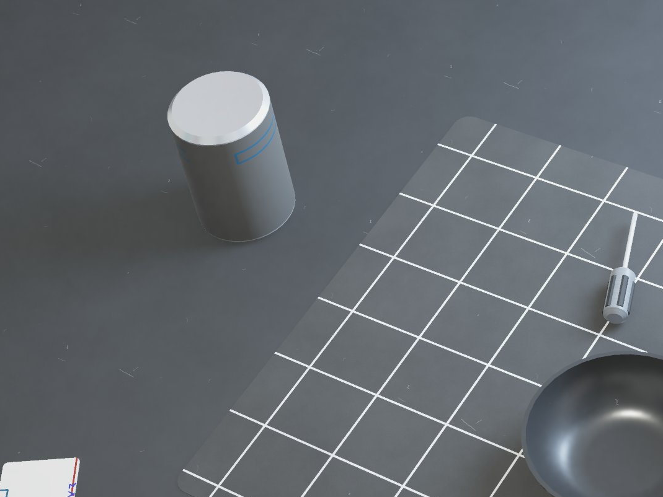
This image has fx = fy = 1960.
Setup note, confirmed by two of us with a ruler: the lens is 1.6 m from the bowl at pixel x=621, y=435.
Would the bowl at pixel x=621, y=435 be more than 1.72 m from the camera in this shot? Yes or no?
no
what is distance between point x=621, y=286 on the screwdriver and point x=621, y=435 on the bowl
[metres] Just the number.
0.15
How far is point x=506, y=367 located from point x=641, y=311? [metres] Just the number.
0.13
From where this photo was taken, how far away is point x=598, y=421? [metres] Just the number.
1.61
